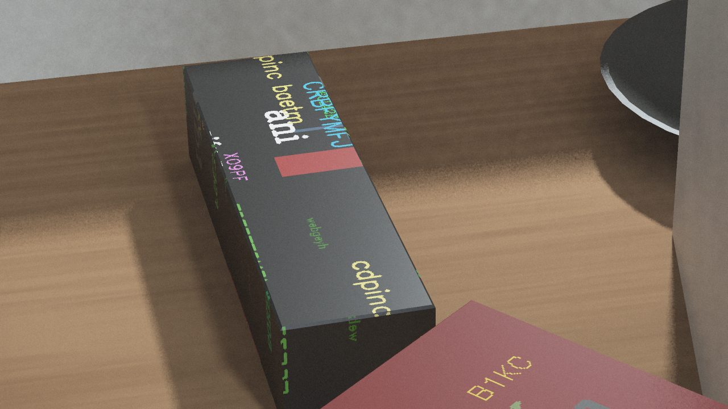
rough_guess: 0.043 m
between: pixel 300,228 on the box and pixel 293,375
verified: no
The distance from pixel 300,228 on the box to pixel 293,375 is 0.059 m.
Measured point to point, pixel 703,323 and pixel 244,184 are 0.157 m apart.
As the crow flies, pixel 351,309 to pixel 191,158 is 0.174 m.
